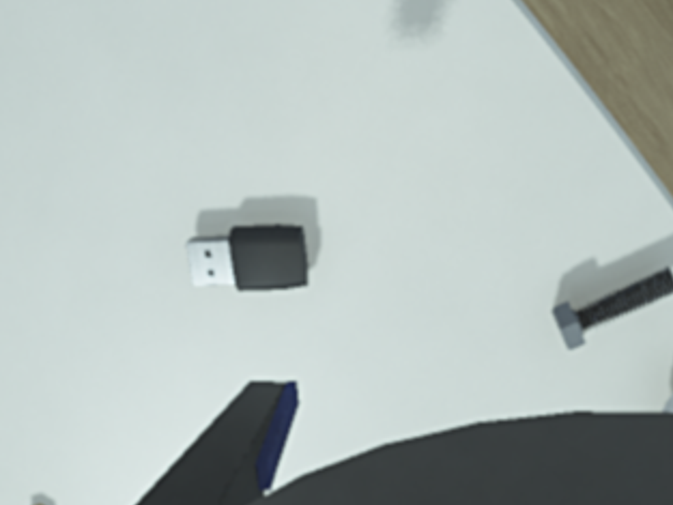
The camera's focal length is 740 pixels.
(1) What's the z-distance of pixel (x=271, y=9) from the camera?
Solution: About 17.2cm.
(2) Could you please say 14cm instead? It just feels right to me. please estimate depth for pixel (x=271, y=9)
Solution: About 17.2cm.
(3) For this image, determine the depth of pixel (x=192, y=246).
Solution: About 18.9cm.
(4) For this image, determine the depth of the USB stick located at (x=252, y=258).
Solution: About 18.7cm.
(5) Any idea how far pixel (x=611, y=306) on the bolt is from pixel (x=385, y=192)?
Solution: About 6.6cm.
